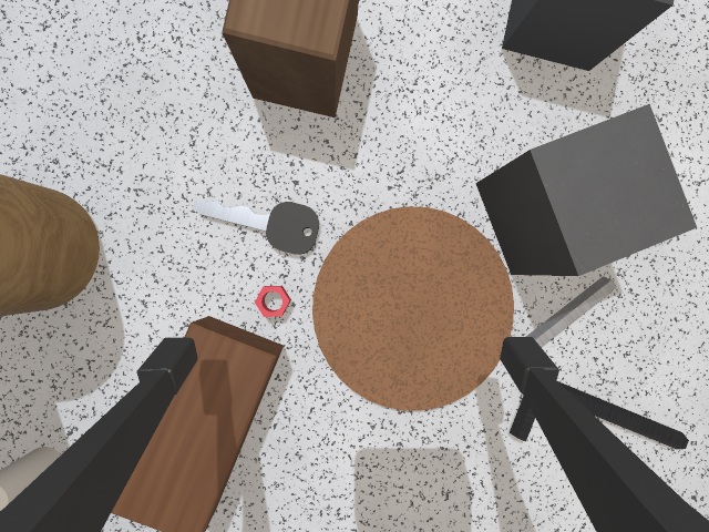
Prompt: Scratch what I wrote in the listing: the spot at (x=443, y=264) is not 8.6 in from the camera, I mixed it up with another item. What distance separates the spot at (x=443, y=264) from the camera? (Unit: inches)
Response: The depth of the spot at (x=443, y=264) is 6.2 in.

